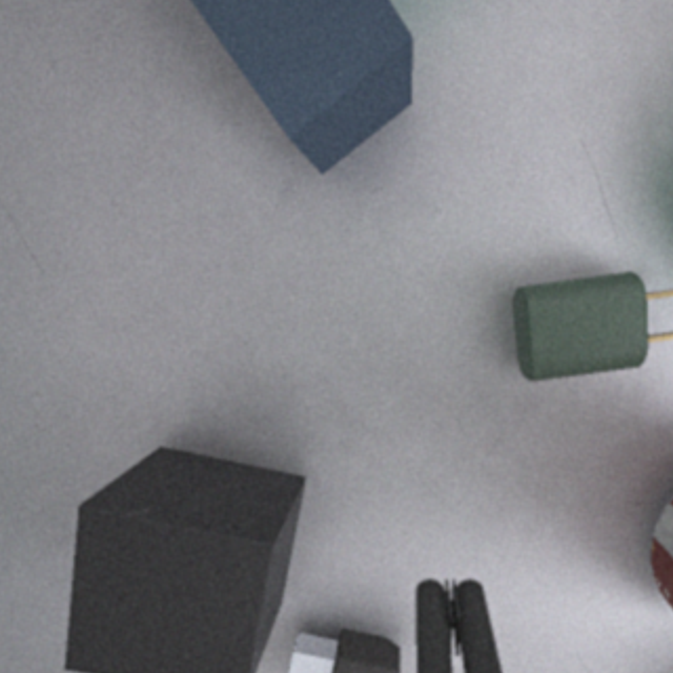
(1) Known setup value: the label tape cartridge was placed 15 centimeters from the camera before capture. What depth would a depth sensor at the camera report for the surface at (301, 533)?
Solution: 19 centimeters
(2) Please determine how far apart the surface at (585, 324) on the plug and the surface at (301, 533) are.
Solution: 12 centimeters
